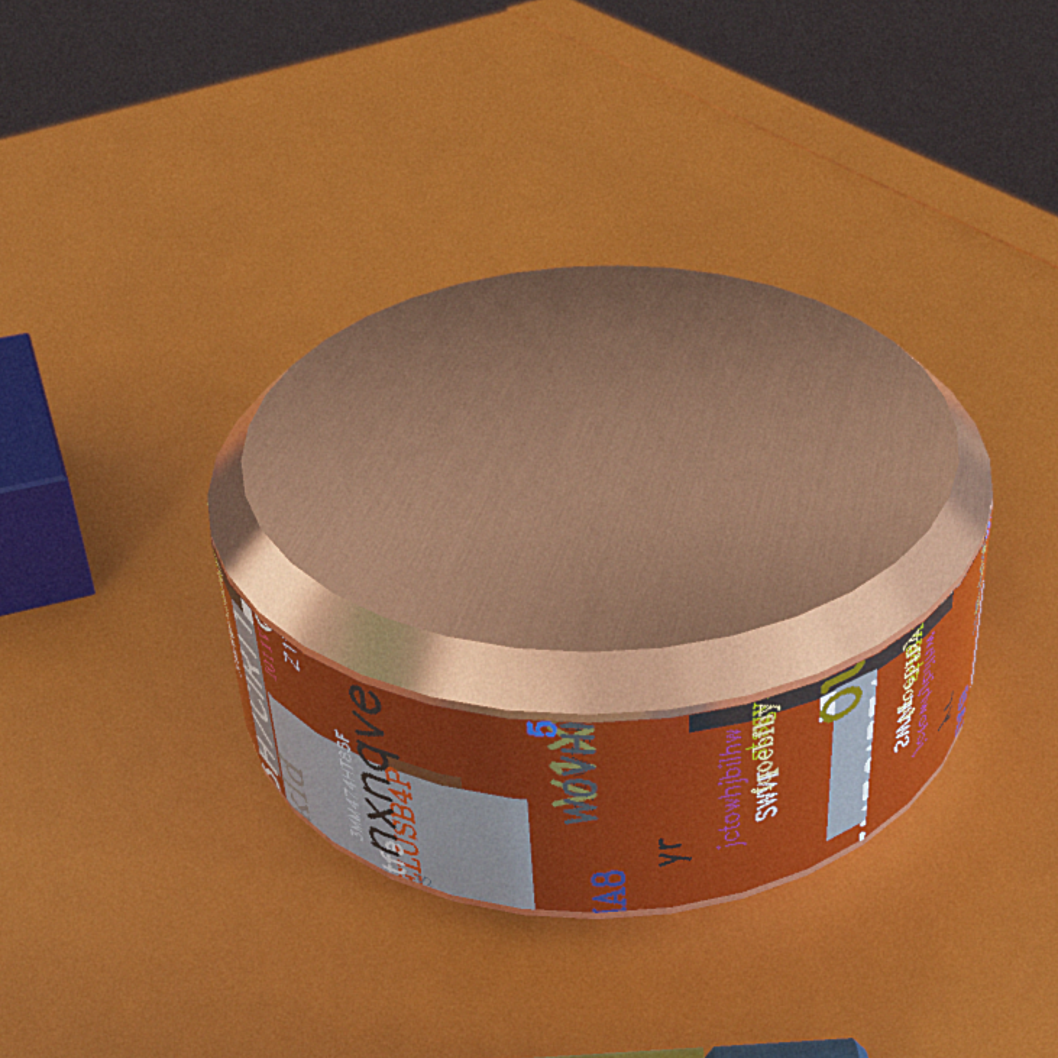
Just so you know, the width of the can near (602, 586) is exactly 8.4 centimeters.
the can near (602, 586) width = 8.4 centimeters
